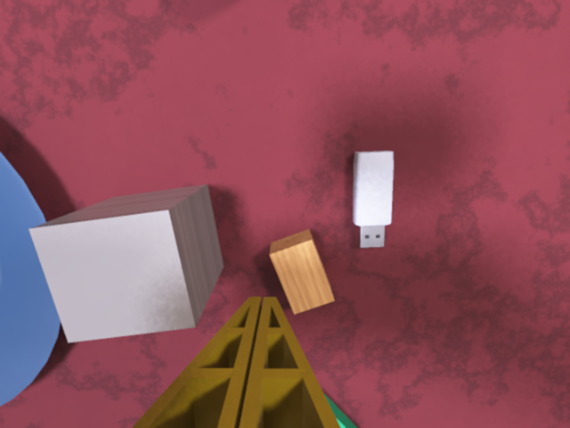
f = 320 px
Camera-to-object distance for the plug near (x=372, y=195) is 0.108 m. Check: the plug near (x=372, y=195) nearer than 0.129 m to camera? yes
